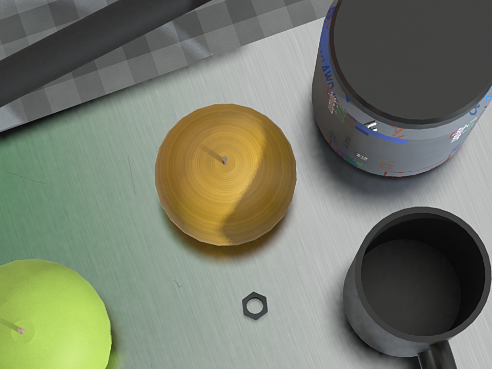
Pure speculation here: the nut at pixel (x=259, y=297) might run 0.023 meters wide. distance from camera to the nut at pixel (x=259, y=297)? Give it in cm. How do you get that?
Actual size: about 1.2 cm
Edges: (243, 307), (266, 304)
Size in the image = sqrt((266 - 243)^2 + (307 - 304)^2) = 23 px
Focal length: about 1690 px
Depth = focal length * actual size / size in the image = 1690 * 1.2 / 23 = 88.2 cm
